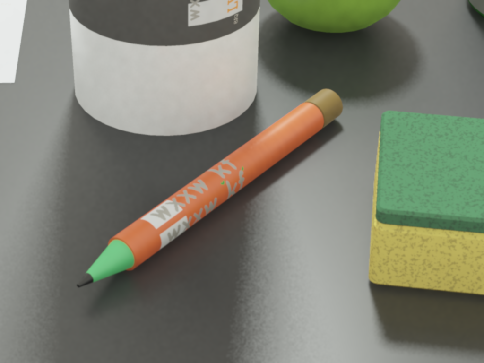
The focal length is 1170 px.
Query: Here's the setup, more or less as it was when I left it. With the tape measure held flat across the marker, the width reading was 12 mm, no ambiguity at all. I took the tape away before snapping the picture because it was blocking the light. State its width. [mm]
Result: Edge to edge, the marker spans 12 mm.
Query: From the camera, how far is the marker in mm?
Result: Seen from the camera, the marker lies at a depth of 405 mm.
